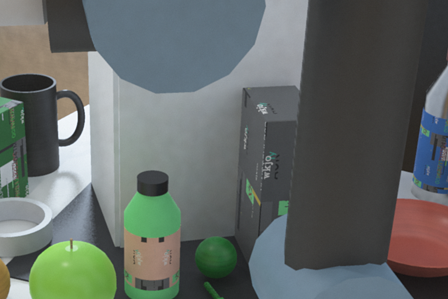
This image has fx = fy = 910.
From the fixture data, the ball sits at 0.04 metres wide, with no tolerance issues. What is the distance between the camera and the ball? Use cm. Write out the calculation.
Actual size: about 4.0 cm (given)
Edges: (195, 257), (236, 257)
Size in the image = 236 - 195 = 41 px
Distance from the camera = focal length * actual size / size in the image = 910 * 4.0 / 41 = 88.8 cm
